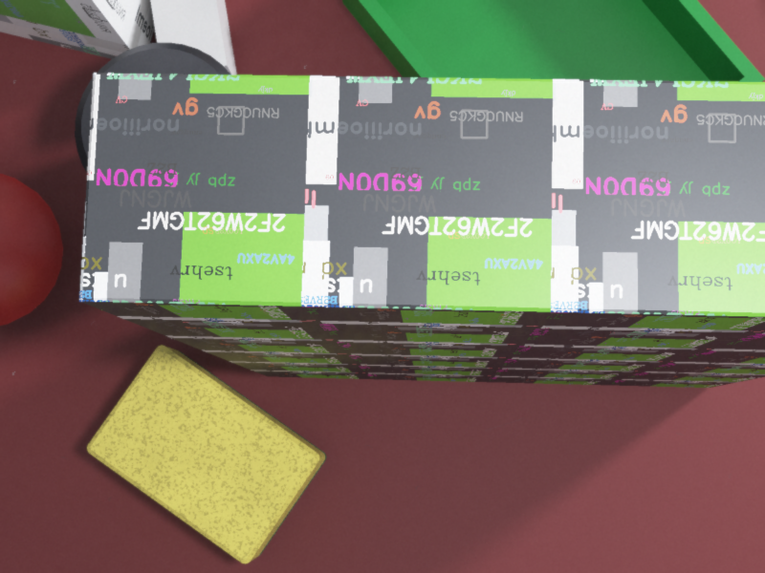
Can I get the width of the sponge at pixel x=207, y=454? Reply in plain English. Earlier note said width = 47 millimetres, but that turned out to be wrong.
That'd be about 63 millimetres.
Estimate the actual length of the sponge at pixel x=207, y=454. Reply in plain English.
95 millimetres, roughly.
